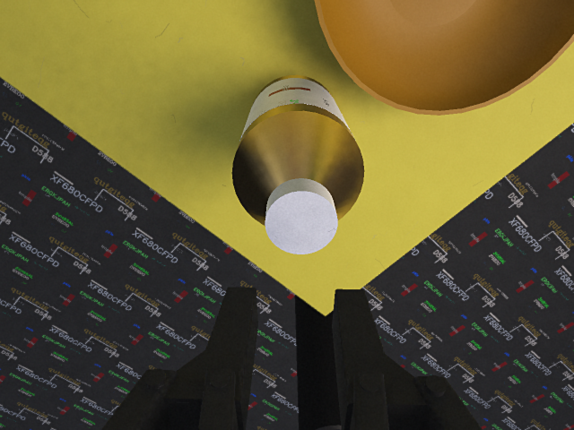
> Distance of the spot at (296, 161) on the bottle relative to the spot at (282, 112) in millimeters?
Approximately 31 millimeters.
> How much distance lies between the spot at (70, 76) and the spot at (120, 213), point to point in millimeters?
approx 976 millimeters
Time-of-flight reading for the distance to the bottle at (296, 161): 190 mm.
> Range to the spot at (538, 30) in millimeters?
The depth is 277 millimeters.
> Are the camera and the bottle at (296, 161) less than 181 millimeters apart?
no
